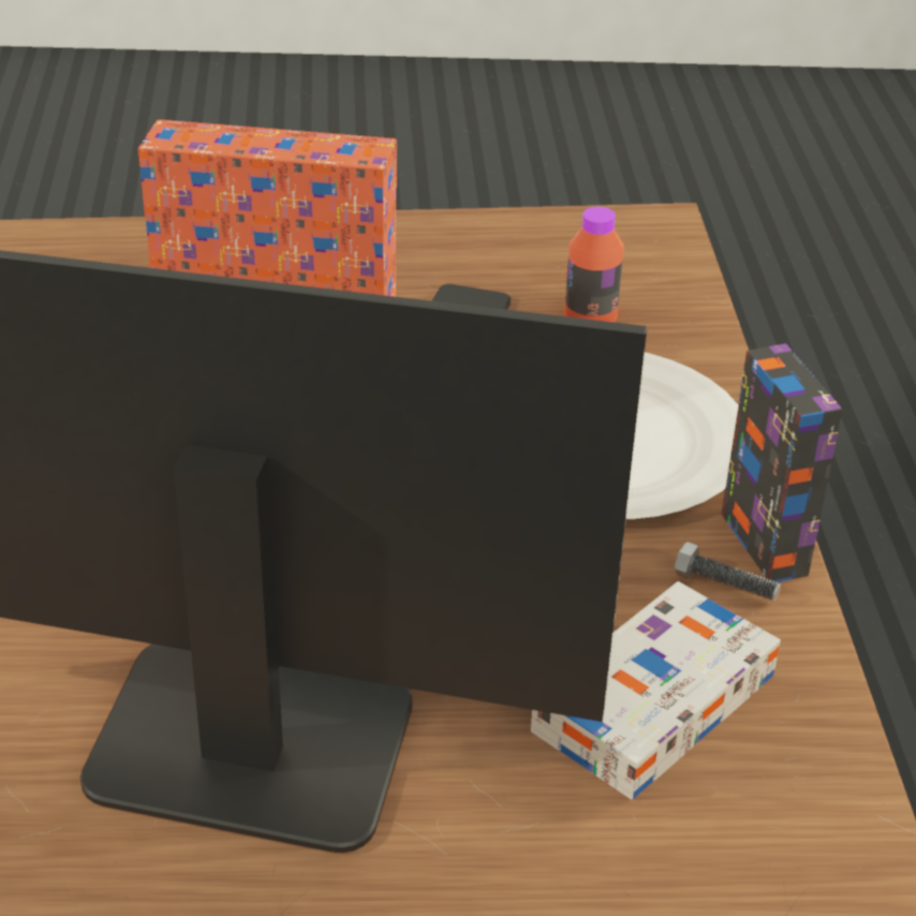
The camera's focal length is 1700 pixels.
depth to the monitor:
108 cm
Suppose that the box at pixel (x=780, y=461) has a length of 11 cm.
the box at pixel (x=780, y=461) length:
11 cm
